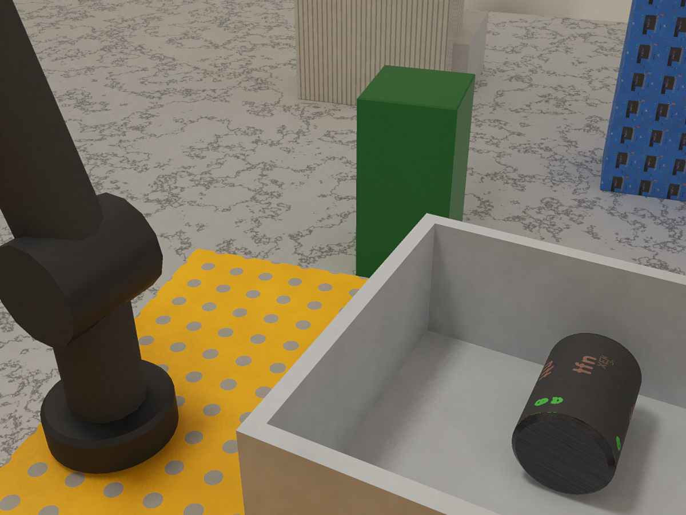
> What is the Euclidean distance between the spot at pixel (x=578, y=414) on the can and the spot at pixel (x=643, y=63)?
Measured point to point, the spot at pixel (x=578, y=414) on the can and the spot at pixel (x=643, y=63) are 2263 mm apart.
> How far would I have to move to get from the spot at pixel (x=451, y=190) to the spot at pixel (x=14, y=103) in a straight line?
Taking depth into account, the spot at pixel (x=451, y=190) and the spot at pixel (x=14, y=103) are 1686 mm apart.
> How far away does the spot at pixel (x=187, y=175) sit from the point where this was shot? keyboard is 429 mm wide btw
Relative to the camera, the spot at pixel (x=187, y=175) sits at a depth of 2907 mm.
